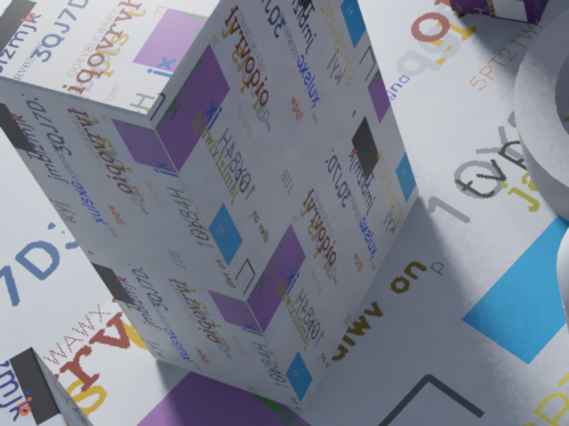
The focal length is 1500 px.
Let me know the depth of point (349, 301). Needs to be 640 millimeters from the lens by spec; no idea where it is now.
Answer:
The distance between the lens and point (349, 301) is 529 millimeters.
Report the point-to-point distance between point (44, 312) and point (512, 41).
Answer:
The distance from point (44, 312) to point (512, 41) is 211 millimeters.
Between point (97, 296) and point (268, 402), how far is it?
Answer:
A straight line from point (268, 402) to point (97, 296) would be 87 millimeters long.
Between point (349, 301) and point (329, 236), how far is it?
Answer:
The Euclidean distance from point (329, 236) to point (349, 301) measures 37 millimeters.
